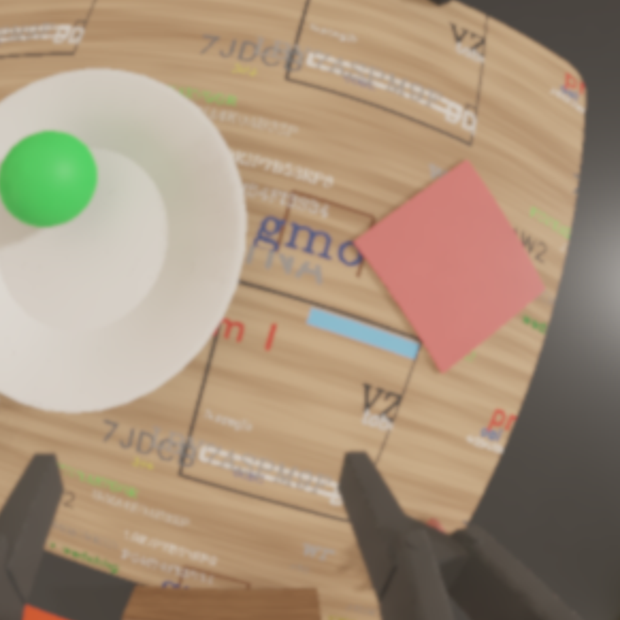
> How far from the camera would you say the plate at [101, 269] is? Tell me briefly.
The depth at the plate at [101, 269] is 178 millimeters.
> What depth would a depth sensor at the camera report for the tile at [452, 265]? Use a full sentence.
The camera is separated from the tile at [452, 265] by 198 millimeters.
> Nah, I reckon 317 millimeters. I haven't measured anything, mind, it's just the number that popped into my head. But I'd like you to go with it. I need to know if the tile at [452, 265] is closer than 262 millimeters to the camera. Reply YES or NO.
YES.
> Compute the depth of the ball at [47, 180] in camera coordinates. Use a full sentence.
Relative to the camera, the ball at [47, 180] sits at a depth of 136 millimeters.
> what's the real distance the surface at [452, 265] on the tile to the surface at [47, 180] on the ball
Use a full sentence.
A straight line from the surface at [452, 265] on the tile to the surface at [47, 180] on the ball would be 173 millimeters long.
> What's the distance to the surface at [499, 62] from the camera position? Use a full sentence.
The camera sees the surface at [499, 62] at a depth of 198 millimeters.
